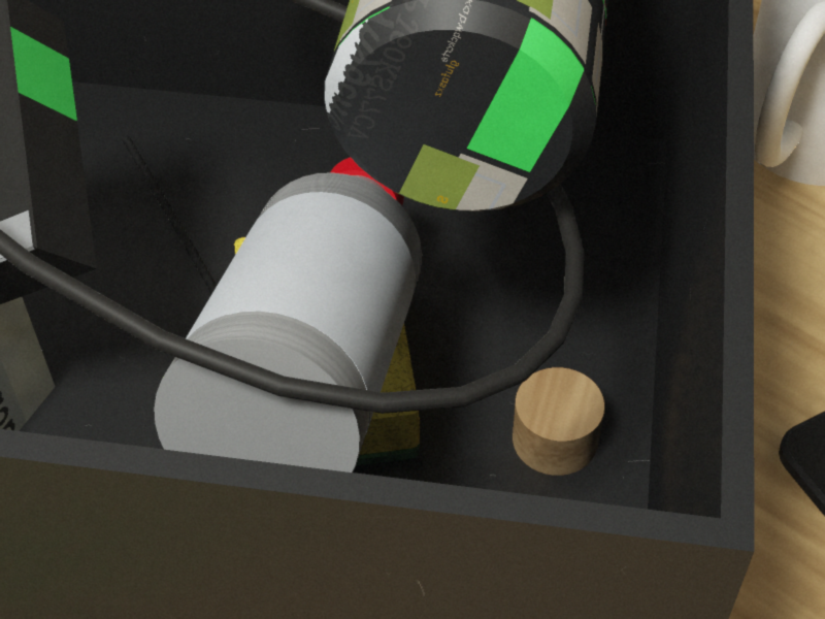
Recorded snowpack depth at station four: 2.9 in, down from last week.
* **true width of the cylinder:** 1.2 in
